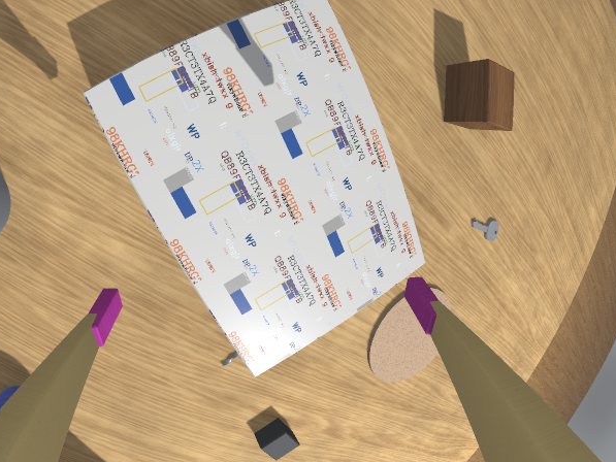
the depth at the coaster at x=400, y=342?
about 0.315 metres
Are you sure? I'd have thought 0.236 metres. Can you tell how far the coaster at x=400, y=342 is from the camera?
about 0.315 metres
